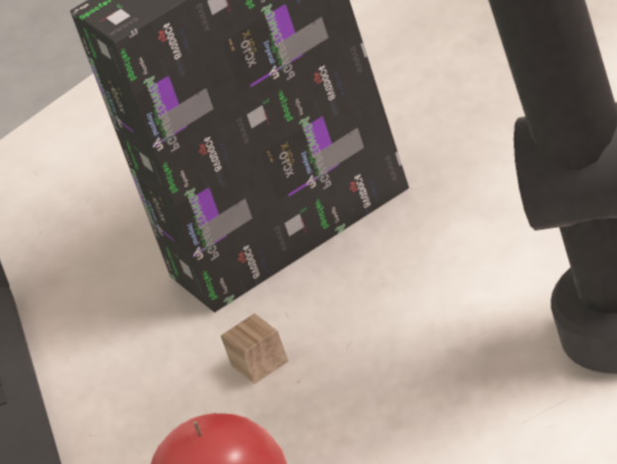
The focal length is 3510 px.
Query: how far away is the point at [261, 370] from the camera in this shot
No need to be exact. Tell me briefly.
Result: The depth is 7ft.
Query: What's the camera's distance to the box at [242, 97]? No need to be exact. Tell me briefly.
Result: 7ft or so.
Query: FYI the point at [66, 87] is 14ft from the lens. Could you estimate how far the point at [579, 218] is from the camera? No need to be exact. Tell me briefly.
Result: 7ft from the camera.
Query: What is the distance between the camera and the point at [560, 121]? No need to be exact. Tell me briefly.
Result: 7ft.
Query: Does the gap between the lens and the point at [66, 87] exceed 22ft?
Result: no
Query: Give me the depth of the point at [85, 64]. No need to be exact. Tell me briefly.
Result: It's 14ft away.
